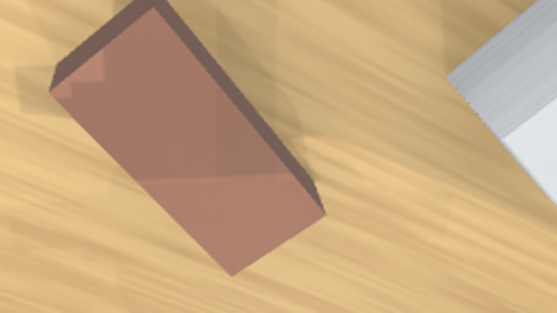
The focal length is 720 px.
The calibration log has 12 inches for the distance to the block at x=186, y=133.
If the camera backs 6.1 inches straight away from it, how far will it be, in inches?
18.1
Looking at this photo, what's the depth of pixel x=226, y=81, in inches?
12.5
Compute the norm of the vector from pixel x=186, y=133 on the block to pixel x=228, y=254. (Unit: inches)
2.6
